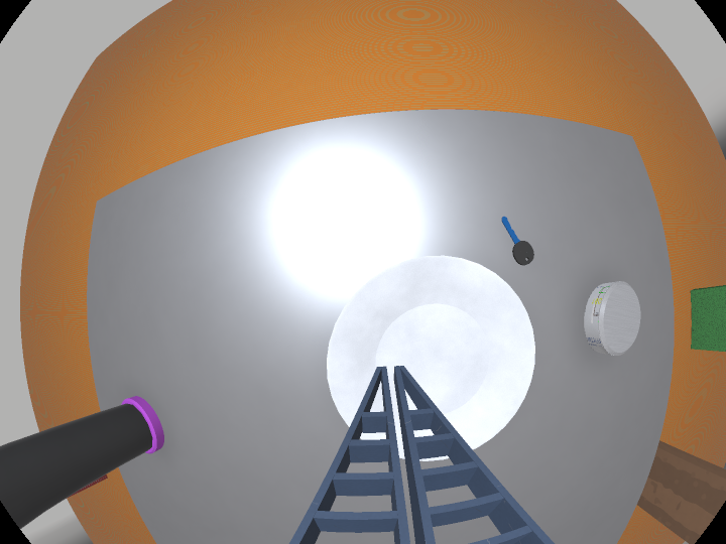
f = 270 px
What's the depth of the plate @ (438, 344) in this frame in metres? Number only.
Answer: 0.242
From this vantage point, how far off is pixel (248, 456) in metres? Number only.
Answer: 0.246
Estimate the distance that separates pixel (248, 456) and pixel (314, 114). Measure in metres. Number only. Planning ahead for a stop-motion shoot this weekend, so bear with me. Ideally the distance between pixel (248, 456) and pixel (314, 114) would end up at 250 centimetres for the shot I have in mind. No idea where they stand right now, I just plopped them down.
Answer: 1.222
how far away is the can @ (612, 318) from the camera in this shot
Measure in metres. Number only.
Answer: 0.195
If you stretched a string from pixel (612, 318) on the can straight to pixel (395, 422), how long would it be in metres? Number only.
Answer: 0.258
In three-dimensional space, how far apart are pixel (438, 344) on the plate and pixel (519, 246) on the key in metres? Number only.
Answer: 0.134
